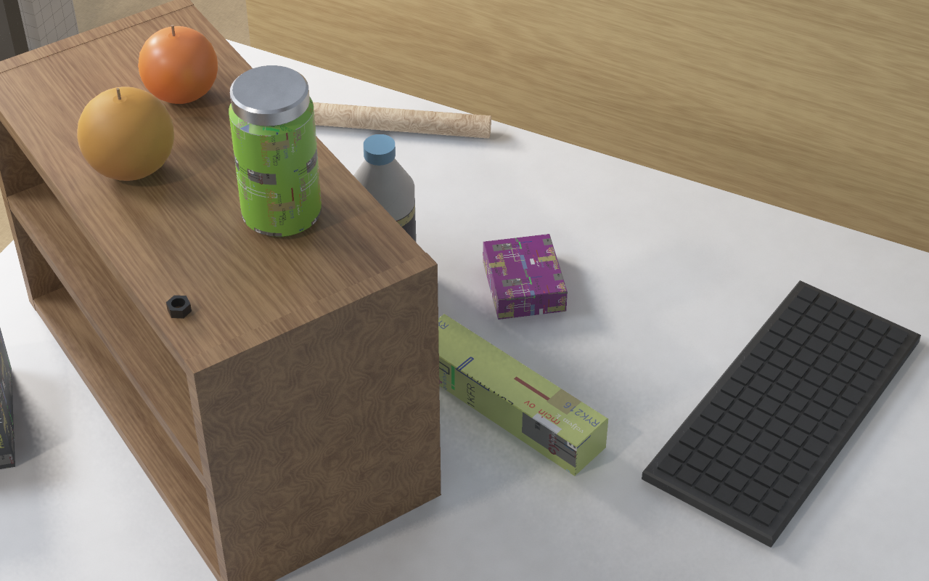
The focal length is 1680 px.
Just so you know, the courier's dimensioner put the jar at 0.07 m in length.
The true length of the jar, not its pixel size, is 0.07 m.
